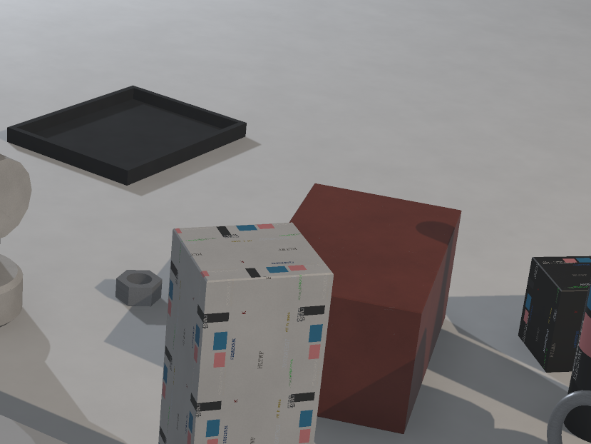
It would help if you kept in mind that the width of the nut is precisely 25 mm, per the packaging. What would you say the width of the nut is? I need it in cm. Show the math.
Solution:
Physical size = 2.5 cm (given)
So the width is 2.5 cm.
